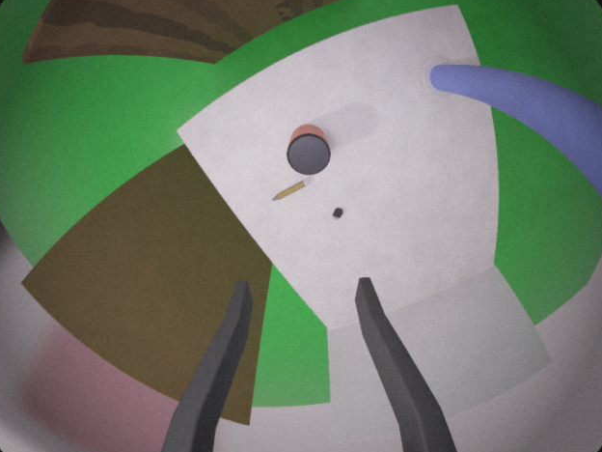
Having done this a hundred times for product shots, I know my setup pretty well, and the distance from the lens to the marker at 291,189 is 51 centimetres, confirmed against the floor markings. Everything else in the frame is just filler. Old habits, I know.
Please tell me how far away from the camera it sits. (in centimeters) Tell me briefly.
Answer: That's 51 centimetres.
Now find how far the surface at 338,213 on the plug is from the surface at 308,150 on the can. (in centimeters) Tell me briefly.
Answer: Straight line: 22 centimetres.
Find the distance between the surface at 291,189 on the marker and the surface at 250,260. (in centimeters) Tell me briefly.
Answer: 80.4 centimetres
